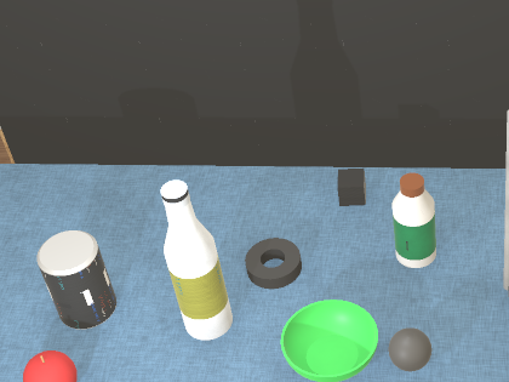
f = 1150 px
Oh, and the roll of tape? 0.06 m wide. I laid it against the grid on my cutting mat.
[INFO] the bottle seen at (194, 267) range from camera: 1.1 m
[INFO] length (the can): 0.1 m
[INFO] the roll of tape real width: 0.06 m
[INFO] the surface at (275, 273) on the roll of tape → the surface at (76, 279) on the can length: 0.21 m
